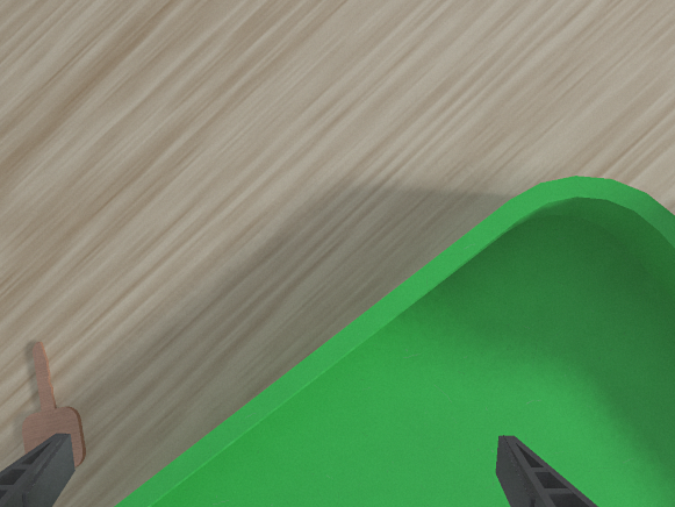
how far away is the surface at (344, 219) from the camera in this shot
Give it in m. 0.275
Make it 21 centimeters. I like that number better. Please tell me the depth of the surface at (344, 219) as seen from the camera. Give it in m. 0.275
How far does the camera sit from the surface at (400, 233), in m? 0.271
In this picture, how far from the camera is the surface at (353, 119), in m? 0.28
